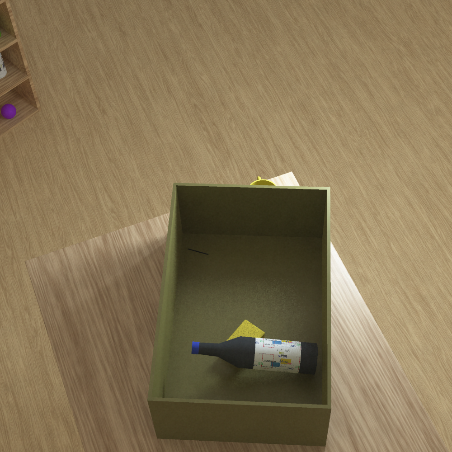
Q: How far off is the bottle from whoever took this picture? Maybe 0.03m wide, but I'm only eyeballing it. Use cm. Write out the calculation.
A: Actual span ~ 7.5 cm
Edges: (253, 369), (256, 337)
Apparent span = sqrt((256 - 253)**2 + (369 - 337)**2) = 32 px
Focal length ~ 900 px
Distance from the camera = focal length * actual span / apparent span = 900 * 7.5 / 32 = 210.9 cm
